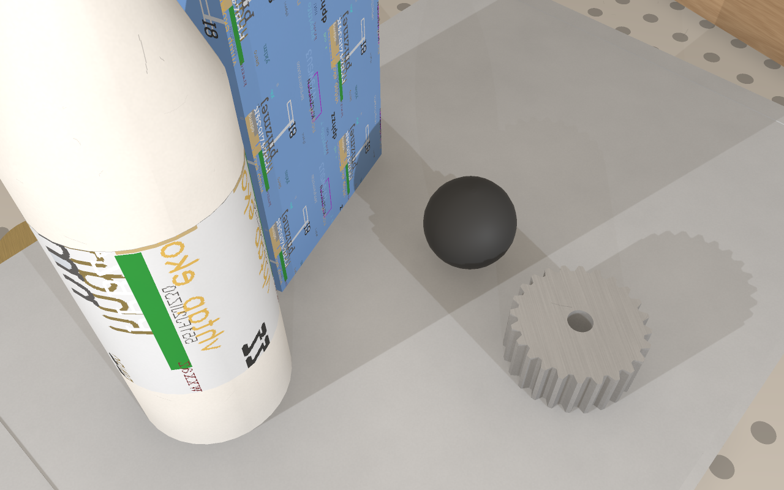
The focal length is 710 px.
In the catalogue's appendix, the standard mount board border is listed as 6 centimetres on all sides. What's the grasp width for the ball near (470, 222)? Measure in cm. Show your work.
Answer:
Depth ≈ 29.4 cm
Edge pixels: (423, 222), (516, 222)
Span in the image = 516 − 423 = 93 px
Real span = depth × span in the image ÷ focal length = 29.4 × 93 ÷ 710 = 3.9 cm
